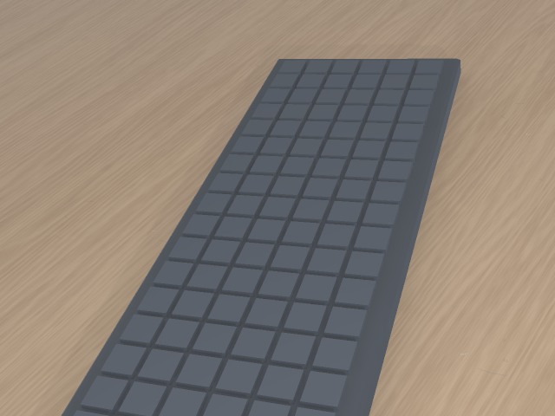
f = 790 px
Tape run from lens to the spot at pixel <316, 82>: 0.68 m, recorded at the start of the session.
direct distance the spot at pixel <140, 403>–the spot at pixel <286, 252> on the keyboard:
0.14 m
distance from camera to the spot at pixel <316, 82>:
0.68 m
